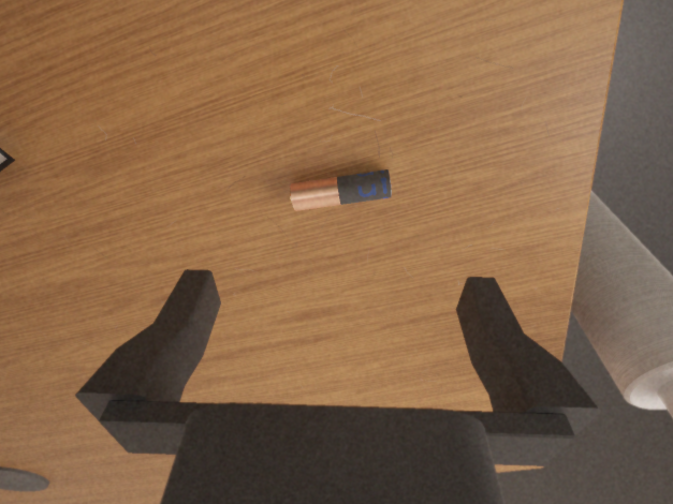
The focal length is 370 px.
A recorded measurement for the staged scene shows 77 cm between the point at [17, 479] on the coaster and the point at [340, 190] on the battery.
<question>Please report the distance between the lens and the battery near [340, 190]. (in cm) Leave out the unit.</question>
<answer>21.9</answer>
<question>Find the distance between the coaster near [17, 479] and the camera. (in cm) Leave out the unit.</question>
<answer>60.2</answer>
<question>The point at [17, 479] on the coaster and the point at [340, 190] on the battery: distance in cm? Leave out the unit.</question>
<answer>77</answer>
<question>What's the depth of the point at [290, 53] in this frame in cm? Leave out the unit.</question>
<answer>18.3</answer>
